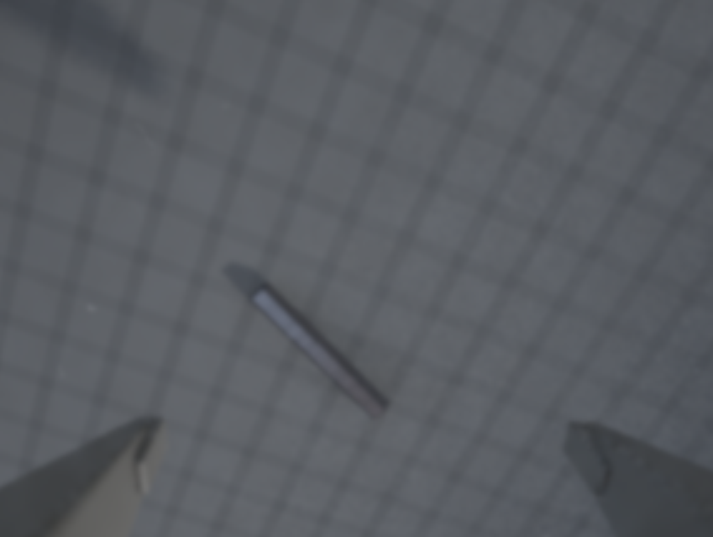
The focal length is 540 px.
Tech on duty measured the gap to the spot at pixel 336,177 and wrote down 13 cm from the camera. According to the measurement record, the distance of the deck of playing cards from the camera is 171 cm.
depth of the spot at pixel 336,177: 13 cm
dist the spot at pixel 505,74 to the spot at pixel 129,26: 8.2 cm
